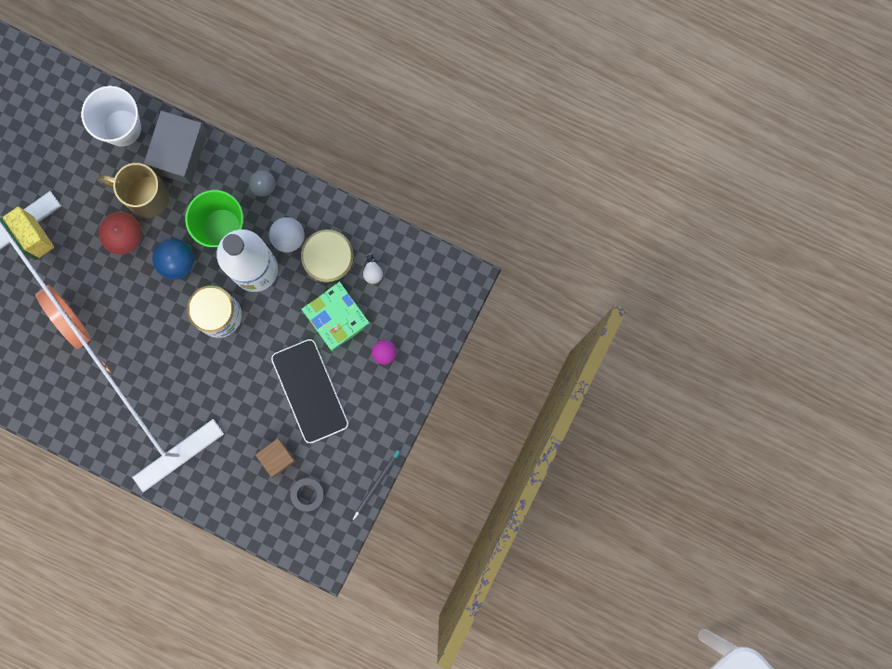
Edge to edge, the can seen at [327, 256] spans 0.3 feet.
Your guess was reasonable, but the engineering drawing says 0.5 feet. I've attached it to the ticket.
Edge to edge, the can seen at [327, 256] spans 0.5 feet.
